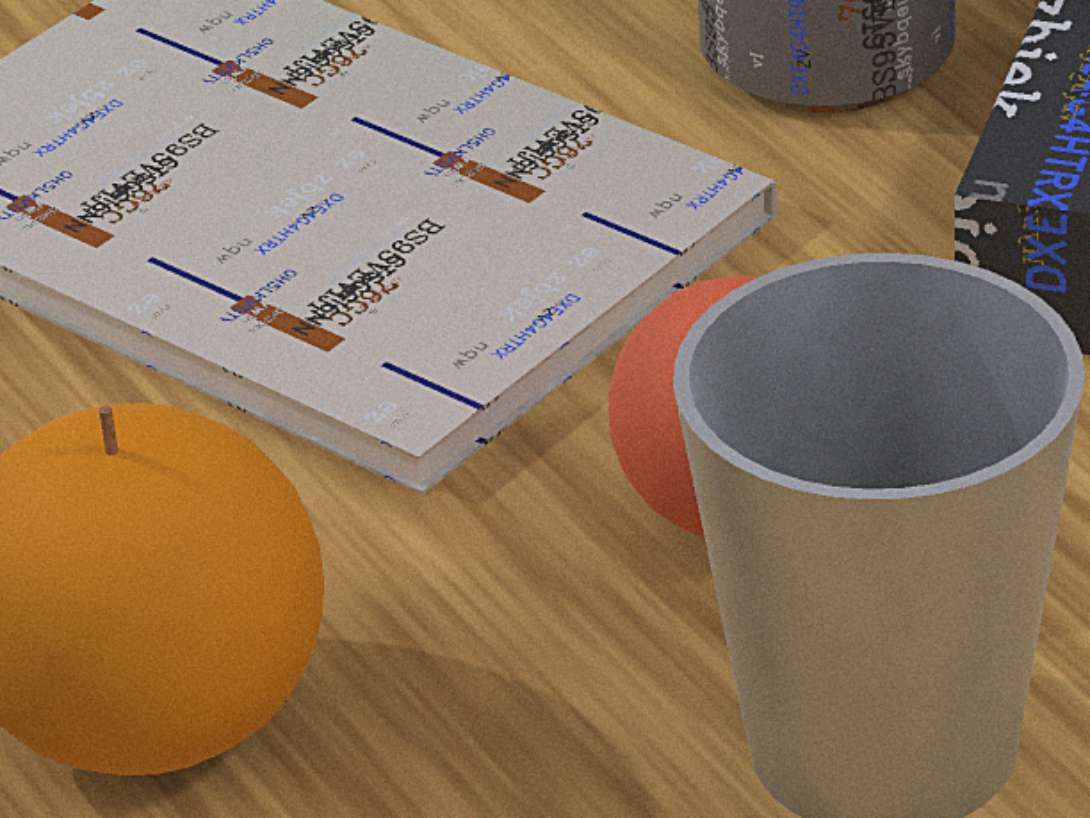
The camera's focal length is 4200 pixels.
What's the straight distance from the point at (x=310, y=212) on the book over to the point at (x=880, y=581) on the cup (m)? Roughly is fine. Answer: approx. 0.26 m
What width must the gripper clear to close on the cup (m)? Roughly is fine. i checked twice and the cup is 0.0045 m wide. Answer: 0.0045 m can't be right. It looks like about 0.07 m.
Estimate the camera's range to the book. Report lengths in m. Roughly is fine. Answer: approx. 0.99 m
